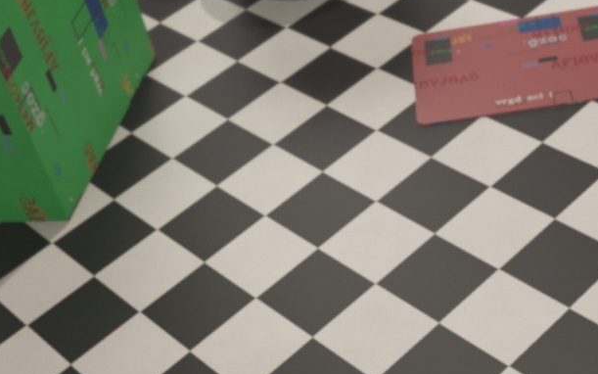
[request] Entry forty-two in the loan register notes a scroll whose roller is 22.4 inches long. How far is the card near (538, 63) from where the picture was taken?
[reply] The depth is 16.4 inches.
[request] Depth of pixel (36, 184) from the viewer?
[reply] 15.7 inches or so.
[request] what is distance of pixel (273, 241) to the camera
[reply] Around 15 inches.
